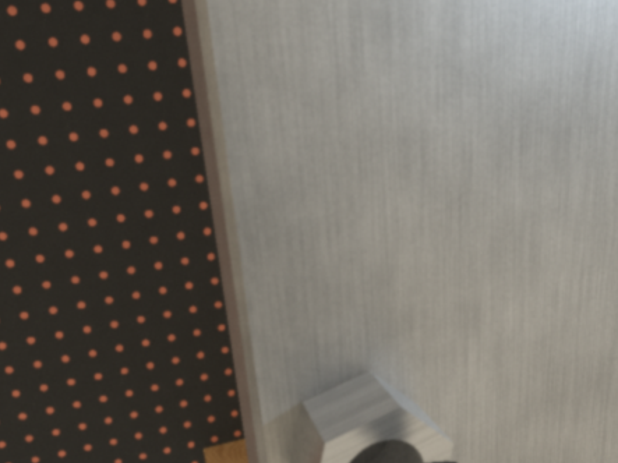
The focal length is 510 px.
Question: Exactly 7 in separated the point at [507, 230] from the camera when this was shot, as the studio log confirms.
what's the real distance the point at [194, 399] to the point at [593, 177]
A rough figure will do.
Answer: 58 in

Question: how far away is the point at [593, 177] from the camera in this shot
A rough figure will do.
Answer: 7 in

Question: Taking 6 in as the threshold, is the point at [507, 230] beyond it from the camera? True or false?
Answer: true

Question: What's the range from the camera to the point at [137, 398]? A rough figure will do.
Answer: 57 in

